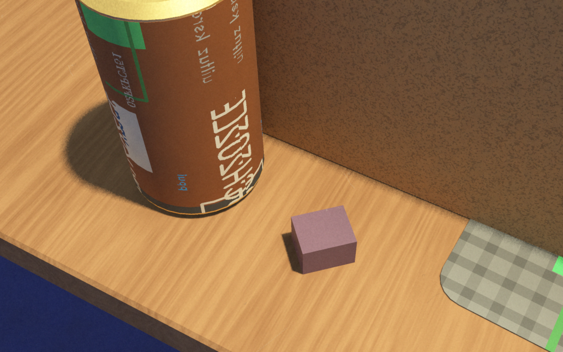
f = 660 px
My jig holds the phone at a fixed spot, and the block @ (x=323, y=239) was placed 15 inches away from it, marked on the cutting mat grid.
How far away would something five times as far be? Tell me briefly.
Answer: That comes to 75 inches.
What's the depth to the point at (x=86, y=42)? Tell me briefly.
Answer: That's 21 inches.
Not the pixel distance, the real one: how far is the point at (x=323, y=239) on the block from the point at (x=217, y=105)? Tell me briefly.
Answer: I get 4 inches.
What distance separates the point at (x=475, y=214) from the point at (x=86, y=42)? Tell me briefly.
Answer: I get 13 inches.
